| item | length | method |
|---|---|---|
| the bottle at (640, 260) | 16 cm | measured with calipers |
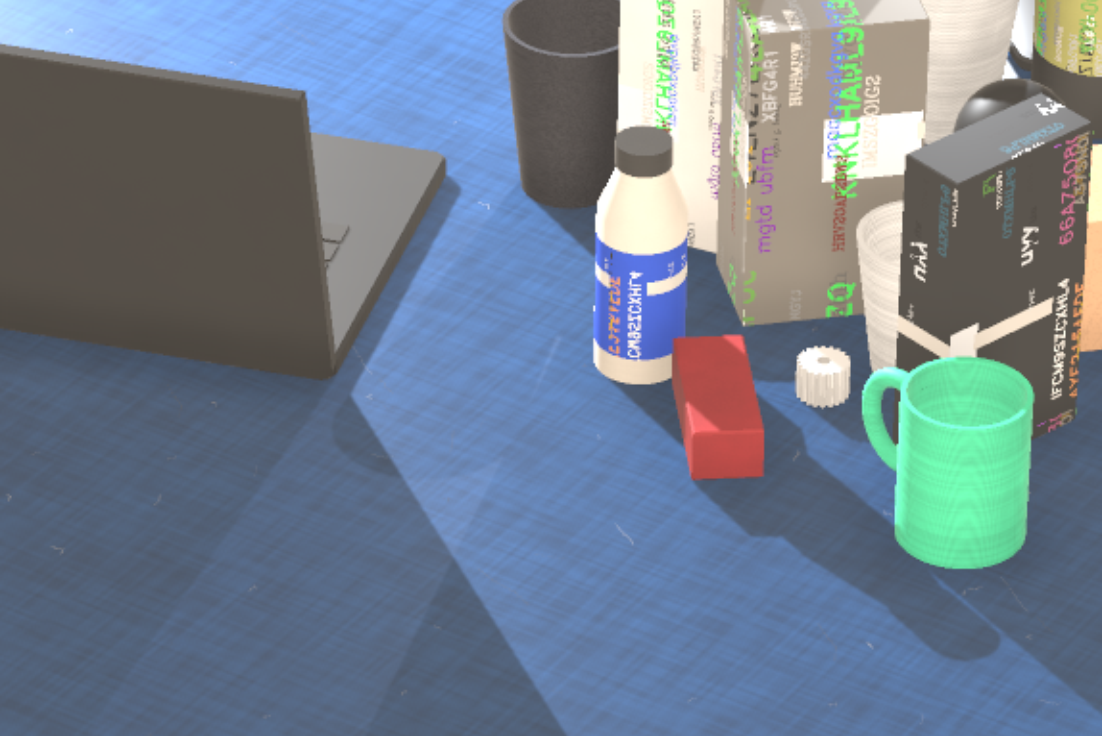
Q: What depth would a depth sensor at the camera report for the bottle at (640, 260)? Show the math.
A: Physical size ≈ 16.0 cm (as stated)
Endpoints: (638, 383), (644, 126)
Size in the image = √((644 - 638)² + (383 - 126)²) = 257 px
Focal length ≈ 7360 px
Distance = focal length × physical size / size in the image = 7360 × 16.0 / 257 = 458.2 cm
